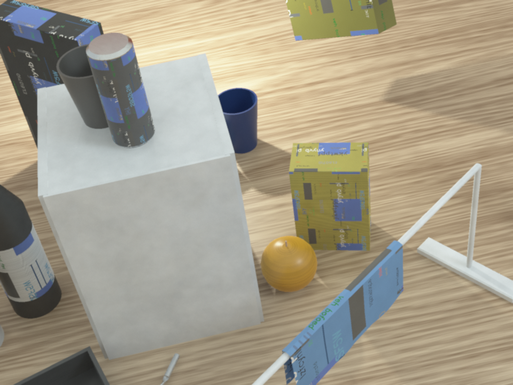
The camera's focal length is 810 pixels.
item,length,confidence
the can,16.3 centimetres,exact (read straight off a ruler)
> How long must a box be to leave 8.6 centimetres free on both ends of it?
33.5 centimetres
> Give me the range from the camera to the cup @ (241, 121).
162.8 centimetres
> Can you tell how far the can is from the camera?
107.8 centimetres
